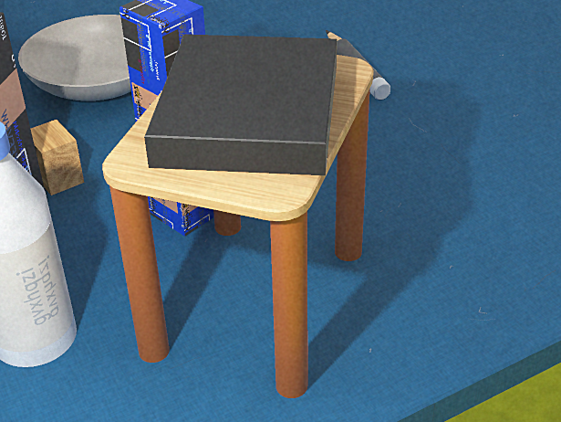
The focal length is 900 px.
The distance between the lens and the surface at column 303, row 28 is 97.2 cm.
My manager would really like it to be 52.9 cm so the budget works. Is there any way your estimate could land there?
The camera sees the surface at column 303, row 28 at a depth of 97.2 cm.
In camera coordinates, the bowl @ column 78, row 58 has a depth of 91.7 cm.
